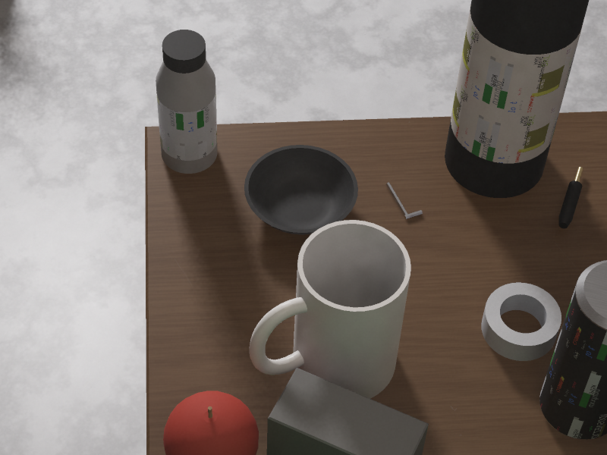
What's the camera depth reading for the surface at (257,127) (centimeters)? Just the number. 104.9
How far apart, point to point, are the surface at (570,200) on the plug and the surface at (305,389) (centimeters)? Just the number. 28.4
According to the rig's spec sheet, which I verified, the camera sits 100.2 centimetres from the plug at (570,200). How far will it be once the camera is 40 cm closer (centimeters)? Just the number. 60.2
